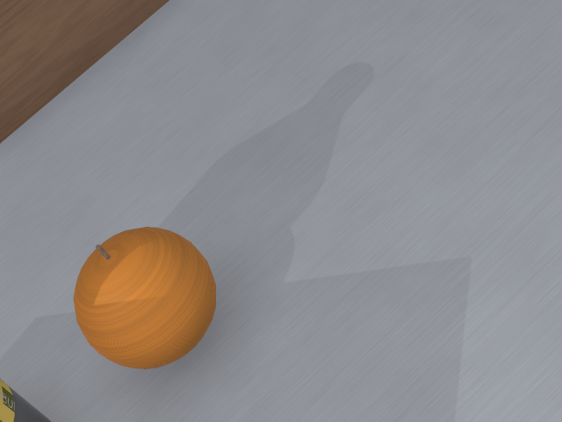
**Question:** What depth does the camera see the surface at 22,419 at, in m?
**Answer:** 0.522

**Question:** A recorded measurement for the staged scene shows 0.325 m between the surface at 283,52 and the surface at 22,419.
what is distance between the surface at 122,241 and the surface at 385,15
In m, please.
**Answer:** 0.268

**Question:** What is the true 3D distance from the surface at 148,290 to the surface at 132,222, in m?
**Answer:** 0.162

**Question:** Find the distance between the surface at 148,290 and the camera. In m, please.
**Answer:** 0.499

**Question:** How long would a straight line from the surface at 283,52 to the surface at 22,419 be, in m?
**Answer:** 0.325

